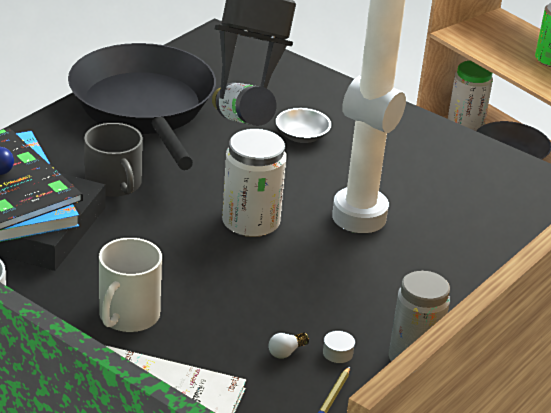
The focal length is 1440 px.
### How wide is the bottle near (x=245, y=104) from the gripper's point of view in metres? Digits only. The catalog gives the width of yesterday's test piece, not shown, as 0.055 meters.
0.04

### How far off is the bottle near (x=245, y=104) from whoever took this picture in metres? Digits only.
1.65

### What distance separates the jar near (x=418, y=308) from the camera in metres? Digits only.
1.8

